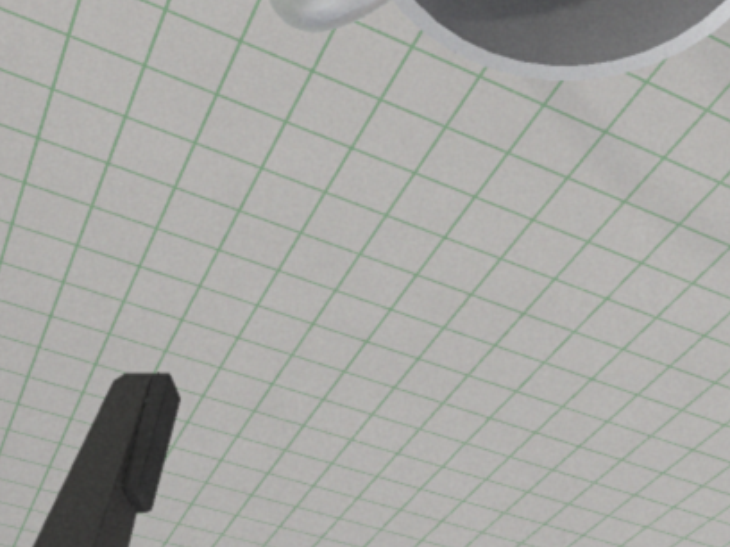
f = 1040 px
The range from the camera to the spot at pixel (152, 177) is 33.8 cm.
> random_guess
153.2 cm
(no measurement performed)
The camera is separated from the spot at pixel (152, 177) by 33.8 cm.
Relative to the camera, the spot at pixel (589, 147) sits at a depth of 31.1 cm.
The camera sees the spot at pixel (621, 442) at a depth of 42.9 cm.
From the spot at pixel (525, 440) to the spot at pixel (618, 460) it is 4.3 cm.
